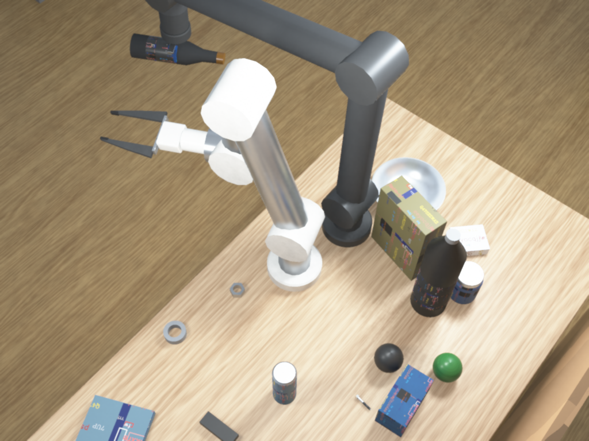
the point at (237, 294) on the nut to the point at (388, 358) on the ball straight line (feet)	1.3
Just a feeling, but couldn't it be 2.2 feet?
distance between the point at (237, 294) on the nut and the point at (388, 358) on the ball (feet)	1.3
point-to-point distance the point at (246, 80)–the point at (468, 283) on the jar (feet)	2.4
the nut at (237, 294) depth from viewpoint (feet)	5.7
